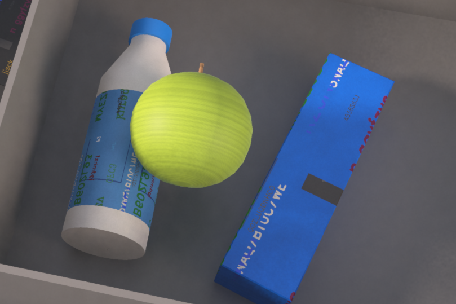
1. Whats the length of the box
About 180 millimetres.
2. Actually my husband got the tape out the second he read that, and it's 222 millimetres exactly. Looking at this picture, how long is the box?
222 millimetres.
